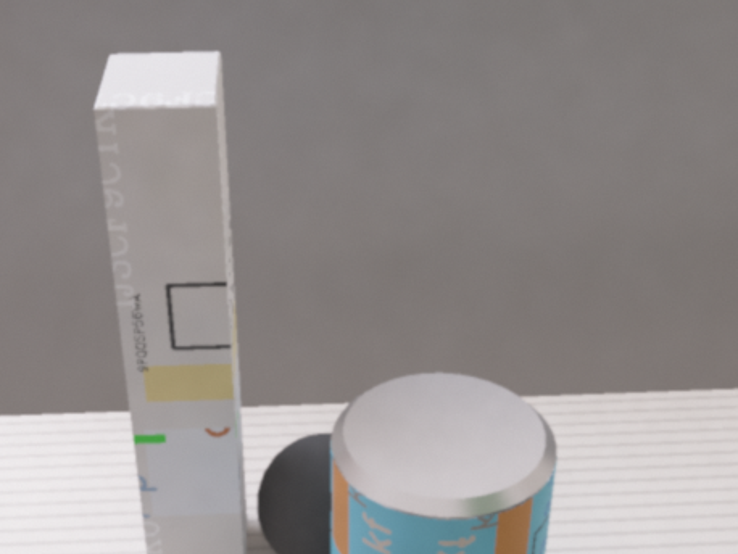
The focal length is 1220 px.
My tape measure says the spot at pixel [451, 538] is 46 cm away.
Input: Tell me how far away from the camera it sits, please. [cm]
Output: 46 cm.
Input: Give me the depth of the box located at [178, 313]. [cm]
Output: 50.7 cm.
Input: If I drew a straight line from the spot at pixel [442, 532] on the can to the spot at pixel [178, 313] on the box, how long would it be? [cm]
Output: 14.3 cm.
